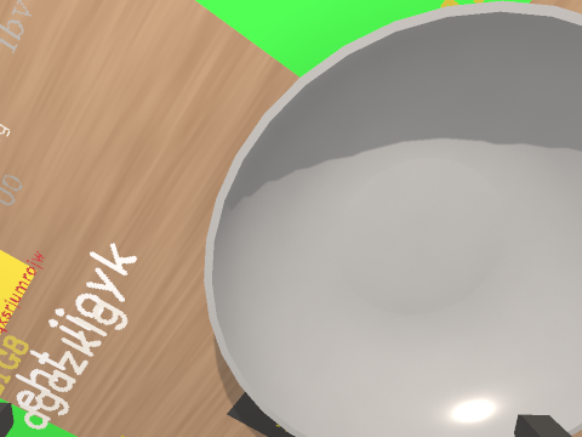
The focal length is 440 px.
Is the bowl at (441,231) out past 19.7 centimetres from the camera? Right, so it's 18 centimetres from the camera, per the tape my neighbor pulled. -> No.
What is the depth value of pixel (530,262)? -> ~18.6 centimetres.
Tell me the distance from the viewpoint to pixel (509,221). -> ~18 centimetres.
